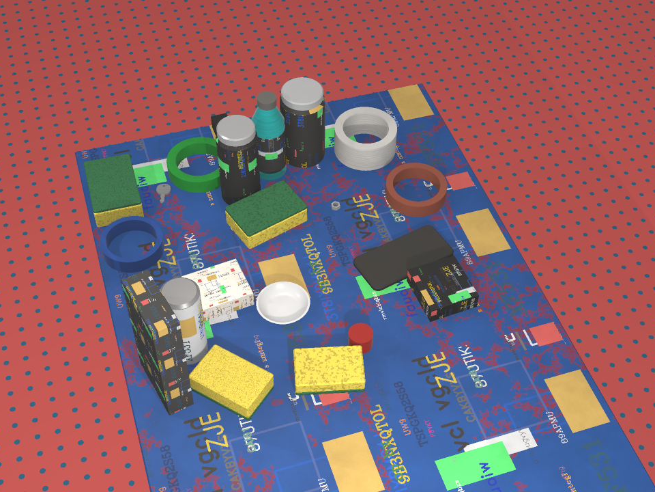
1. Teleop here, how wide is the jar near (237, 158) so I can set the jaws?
0.06 m
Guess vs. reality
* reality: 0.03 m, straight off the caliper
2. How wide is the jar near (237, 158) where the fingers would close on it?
0.03 m
